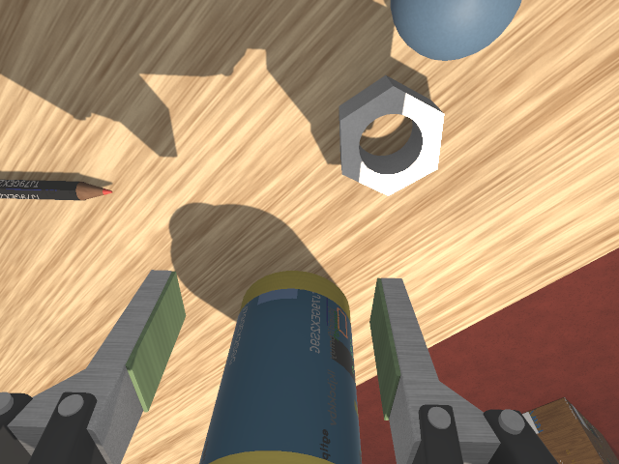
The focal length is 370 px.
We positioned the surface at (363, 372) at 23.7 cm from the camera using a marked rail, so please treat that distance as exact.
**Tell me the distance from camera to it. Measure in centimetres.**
That's given as 23.7 cm.

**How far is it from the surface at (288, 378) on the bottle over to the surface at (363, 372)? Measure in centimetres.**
Straight line: 11.2 cm.

